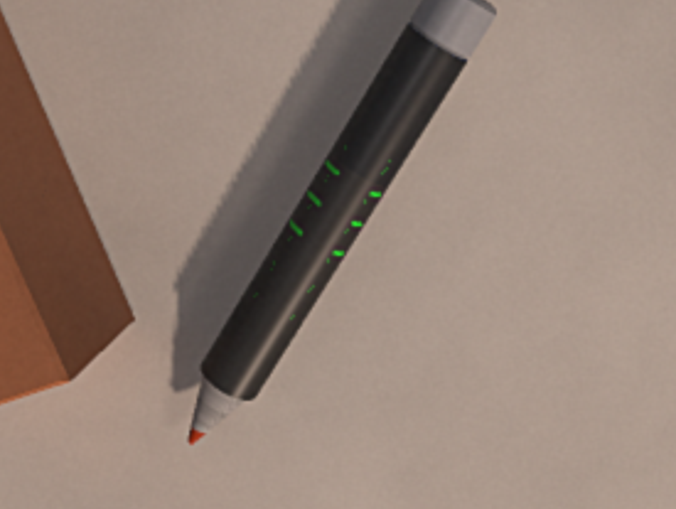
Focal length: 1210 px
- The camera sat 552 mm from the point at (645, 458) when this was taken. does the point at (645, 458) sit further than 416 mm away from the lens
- yep
